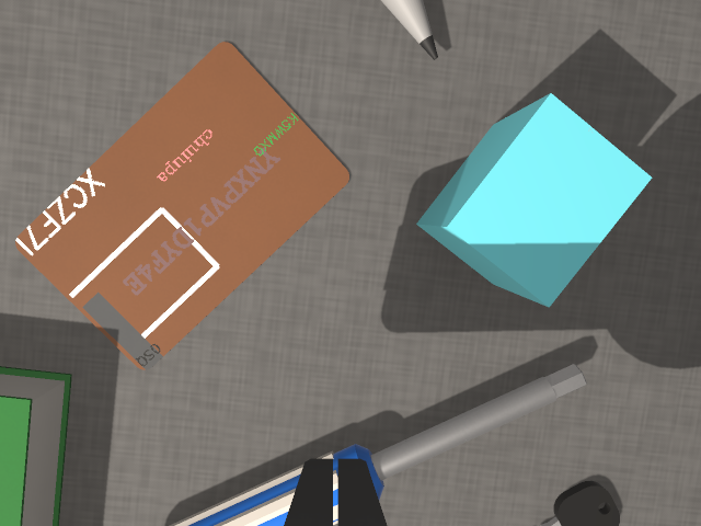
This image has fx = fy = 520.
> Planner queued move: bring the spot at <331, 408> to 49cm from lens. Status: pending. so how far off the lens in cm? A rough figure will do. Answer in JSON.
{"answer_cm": 16}
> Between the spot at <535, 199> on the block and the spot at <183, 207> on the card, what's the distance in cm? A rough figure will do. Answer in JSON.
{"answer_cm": 10}
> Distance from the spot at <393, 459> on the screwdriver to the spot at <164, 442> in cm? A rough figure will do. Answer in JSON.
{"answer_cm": 7}
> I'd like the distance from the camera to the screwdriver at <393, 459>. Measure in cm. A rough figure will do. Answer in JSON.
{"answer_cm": 15}
